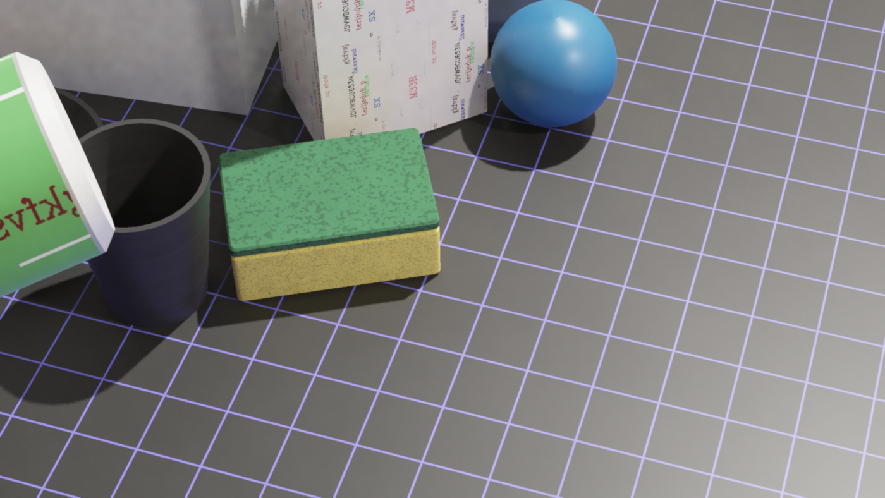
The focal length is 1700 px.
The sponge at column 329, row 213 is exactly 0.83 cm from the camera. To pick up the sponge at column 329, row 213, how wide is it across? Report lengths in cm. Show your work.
0.83 cm can't be right, so I'll go by the picture.
Depth ≈ 82.6 cm
Opposite edges: (227, 227), (434, 198)
Size in pixels = sqrt((434 - 227)^2 + (227 - 198)^2) = 209 px
Physical size = depth * size in pixels / focal length = 82.6 * 209 / 1700 = 10.2 cm
